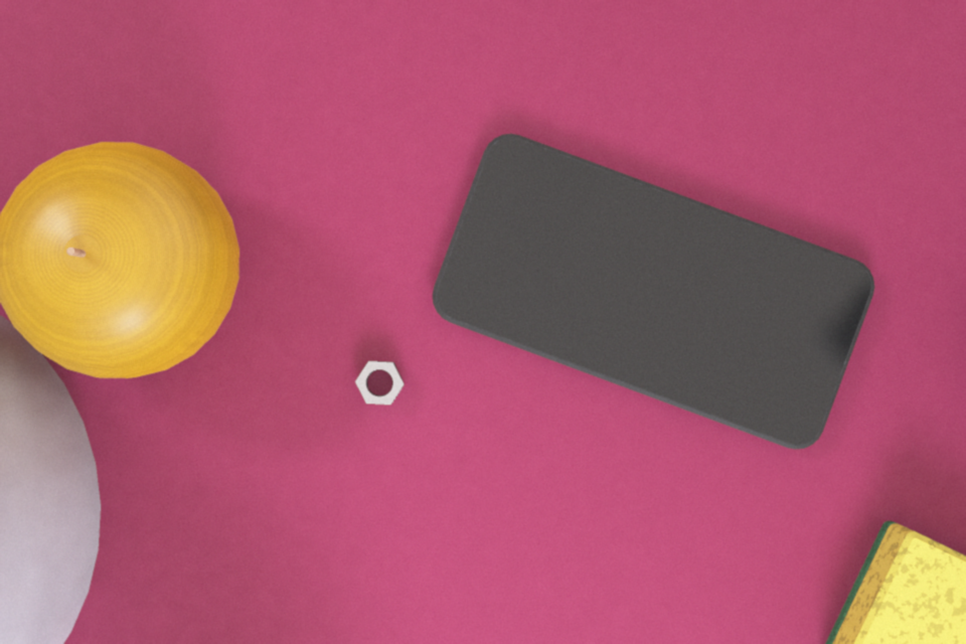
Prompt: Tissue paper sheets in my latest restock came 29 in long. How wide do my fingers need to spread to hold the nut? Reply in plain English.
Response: The physical width of the nut comes out to 0.7 in.

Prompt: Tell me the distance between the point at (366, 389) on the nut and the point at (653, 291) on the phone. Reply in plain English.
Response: Measured in 3D, the distance from the point at (366, 389) on the nut to the point at (653, 291) on the phone is 4.6 in.

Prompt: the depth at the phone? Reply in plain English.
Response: Measured from the camera, the phone is 17.6 in away.

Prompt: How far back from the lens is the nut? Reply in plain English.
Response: In camera coordinates, the nut has a depth of 17.6 in.

